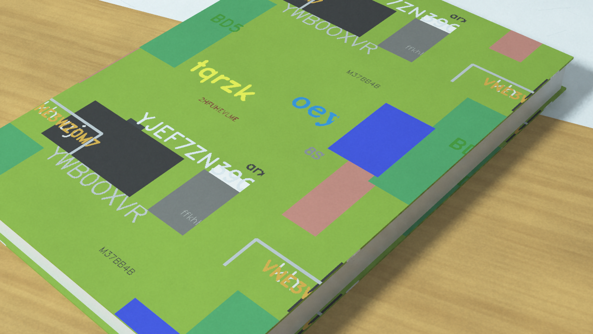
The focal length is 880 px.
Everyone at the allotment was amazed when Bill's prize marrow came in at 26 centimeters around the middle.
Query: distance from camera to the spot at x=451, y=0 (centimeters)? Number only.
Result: 41.5
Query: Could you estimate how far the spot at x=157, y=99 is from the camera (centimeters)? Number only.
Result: 33.8
